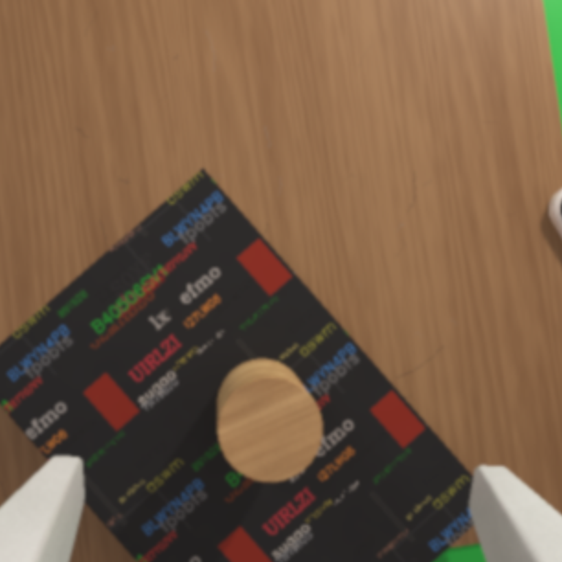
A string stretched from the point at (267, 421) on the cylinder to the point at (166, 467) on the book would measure 7 cm.
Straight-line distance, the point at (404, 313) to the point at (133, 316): 12.2 cm.
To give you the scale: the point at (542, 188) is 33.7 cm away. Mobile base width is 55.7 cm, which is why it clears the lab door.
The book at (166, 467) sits 30.3 cm from the camera.
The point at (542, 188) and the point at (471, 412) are 10.6 cm apart.
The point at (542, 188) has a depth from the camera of 33.7 cm.
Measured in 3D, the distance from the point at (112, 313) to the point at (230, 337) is 4.9 cm.
